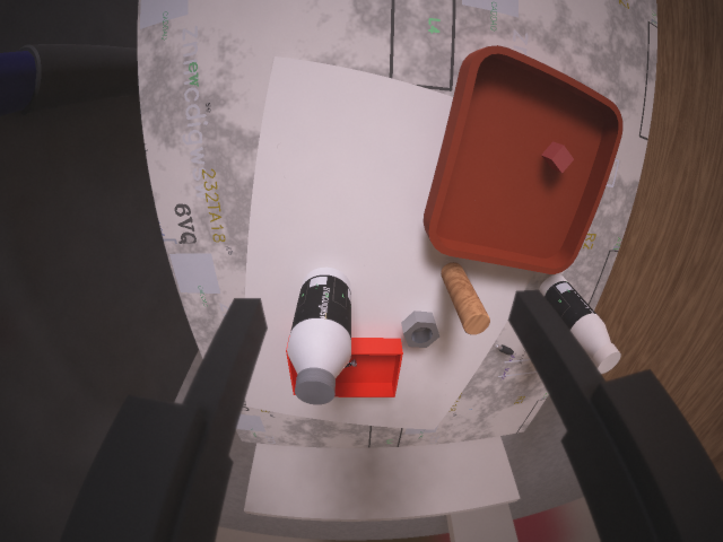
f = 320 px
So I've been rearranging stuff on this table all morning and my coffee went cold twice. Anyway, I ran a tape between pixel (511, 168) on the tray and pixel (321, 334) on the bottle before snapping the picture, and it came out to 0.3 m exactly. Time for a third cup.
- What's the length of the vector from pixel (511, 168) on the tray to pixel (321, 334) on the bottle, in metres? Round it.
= 0.3
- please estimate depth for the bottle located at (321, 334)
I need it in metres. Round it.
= 0.31
